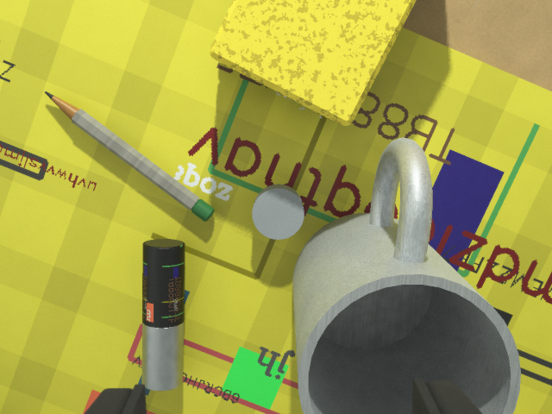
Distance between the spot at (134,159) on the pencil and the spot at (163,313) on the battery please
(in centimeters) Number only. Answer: 6.8
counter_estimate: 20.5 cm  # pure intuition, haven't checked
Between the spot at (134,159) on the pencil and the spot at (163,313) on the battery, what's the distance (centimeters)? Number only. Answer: 6.8
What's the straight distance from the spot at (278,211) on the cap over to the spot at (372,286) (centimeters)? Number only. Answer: 9.2
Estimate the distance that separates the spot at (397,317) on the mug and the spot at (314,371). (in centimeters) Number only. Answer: 7
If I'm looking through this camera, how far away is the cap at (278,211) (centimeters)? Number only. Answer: 26.5
